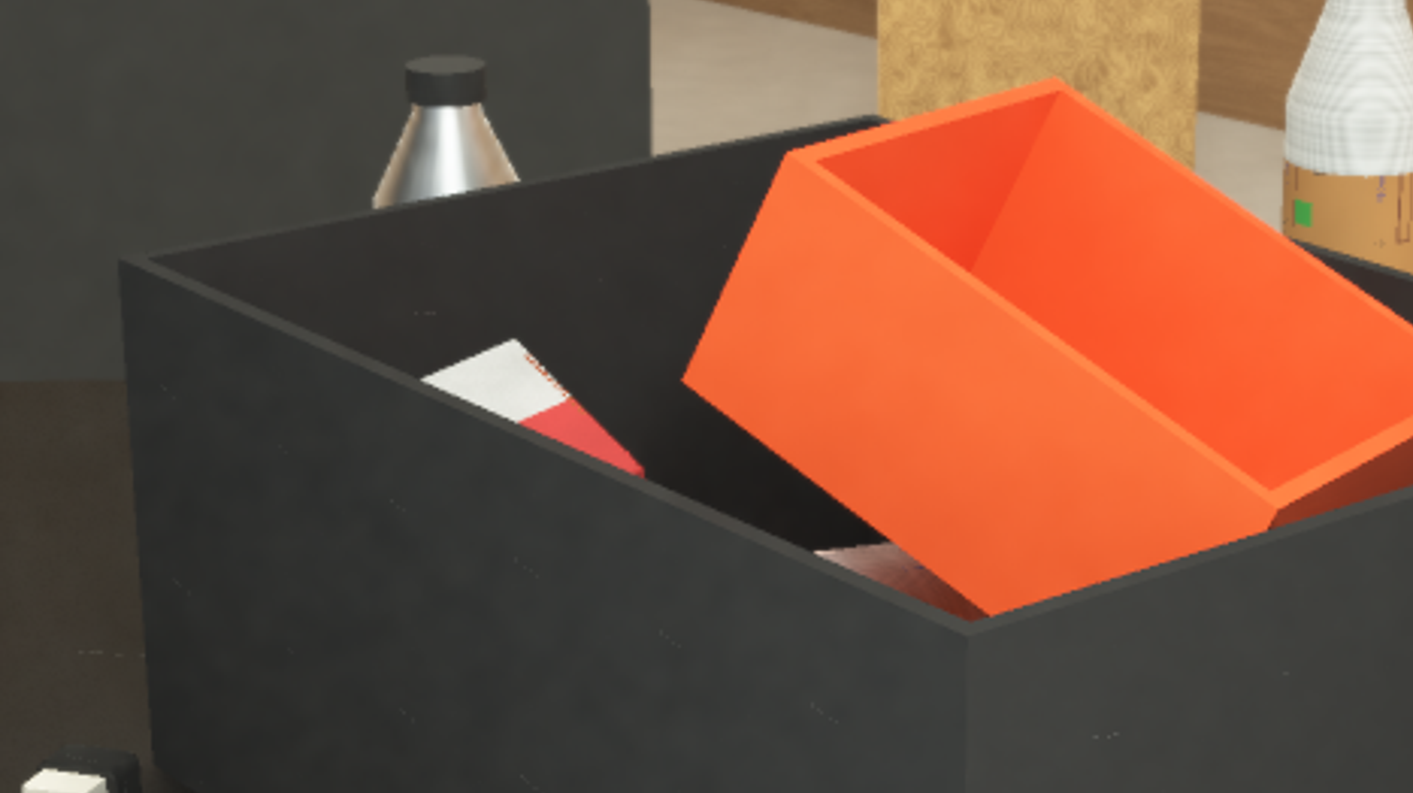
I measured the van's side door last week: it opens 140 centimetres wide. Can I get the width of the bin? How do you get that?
Depth ≈ 92.1 cm
Endpoints: (778, 176), (1280, 525)
Size in pixels = √((1280 - 778)² + (525 - 176)²) = 611 px
Focal length ≈ 3600 px
Actual size = depth · size in pixels / focal length = 92.1 · 611 / 3600 = 15.6 cm
